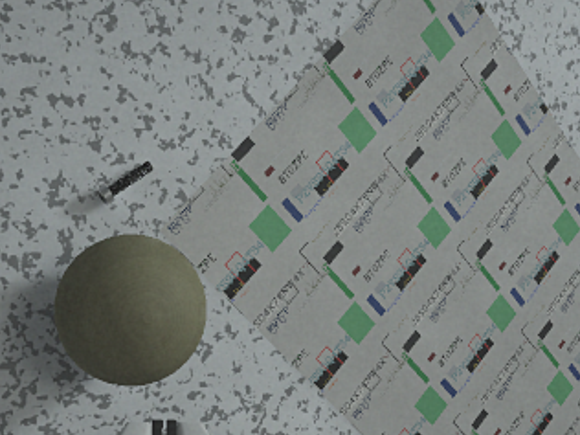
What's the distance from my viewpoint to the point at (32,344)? About 16.3 cm
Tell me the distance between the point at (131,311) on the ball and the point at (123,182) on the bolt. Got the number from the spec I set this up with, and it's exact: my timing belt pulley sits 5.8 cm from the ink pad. About 7 cm
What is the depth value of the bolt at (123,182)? About 18.4 cm
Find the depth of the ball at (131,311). About 13.3 cm
